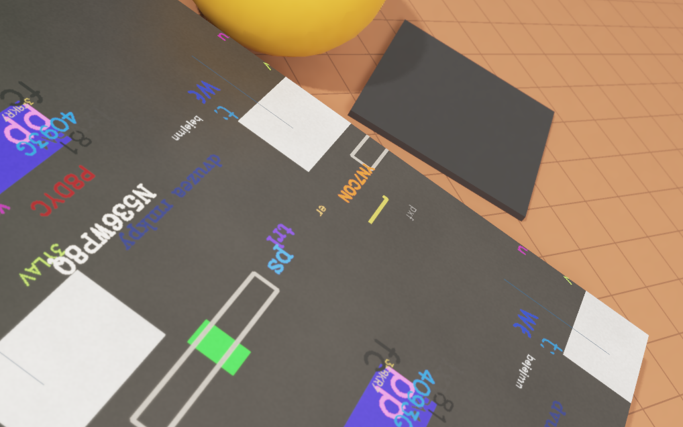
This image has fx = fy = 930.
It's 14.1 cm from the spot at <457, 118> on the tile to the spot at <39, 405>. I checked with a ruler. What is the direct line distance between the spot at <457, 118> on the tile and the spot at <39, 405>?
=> 14.1 cm
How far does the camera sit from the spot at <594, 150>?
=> ~26.3 cm
